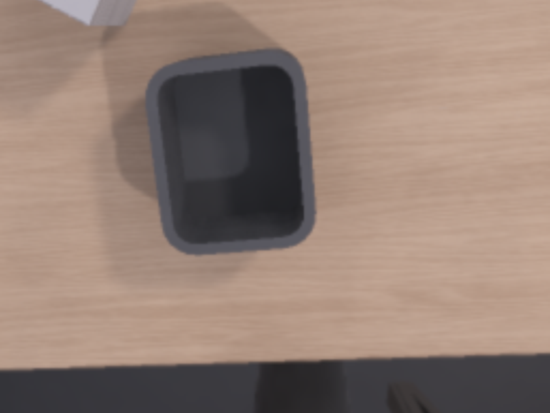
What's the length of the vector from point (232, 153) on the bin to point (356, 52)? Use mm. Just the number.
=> 81
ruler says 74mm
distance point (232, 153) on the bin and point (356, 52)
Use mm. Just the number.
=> 74
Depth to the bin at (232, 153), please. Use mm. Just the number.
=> 377
